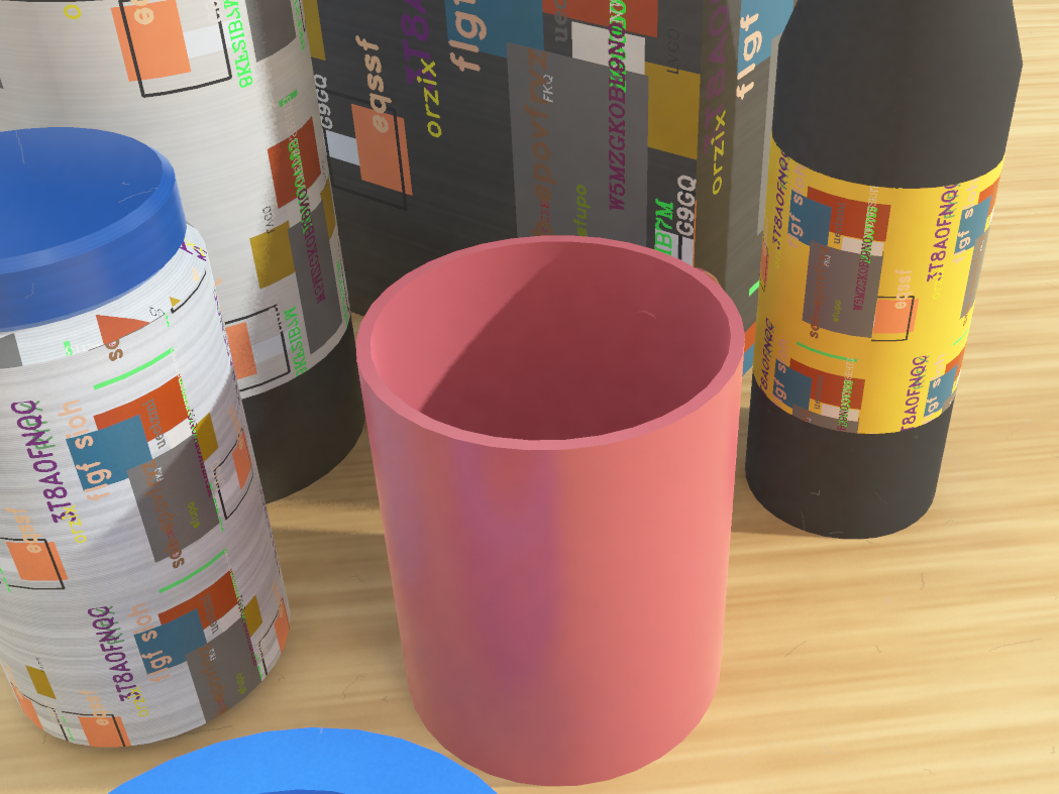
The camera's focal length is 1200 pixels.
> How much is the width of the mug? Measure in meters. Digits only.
0.08
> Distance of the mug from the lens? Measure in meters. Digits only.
0.24
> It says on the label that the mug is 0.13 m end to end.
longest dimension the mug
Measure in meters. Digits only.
0.13
